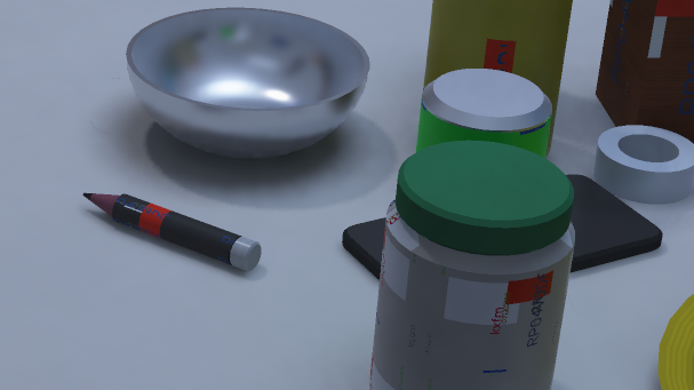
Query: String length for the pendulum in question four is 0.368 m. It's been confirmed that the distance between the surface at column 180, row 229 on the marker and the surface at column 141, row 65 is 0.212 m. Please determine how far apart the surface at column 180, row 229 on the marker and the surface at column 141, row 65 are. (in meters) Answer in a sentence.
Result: As the crow flies, the surface at column 180, row 229 on the marker to the surface at column 141, row 65 is 0.212 m.
